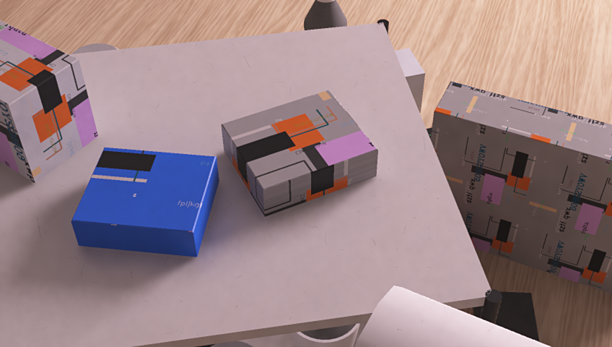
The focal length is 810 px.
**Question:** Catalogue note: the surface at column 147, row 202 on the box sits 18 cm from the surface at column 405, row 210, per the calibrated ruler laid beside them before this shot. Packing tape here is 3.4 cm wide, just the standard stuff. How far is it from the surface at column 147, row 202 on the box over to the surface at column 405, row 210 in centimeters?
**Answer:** 18 cm

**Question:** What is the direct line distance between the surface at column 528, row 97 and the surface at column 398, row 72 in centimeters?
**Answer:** roughly 54 cm

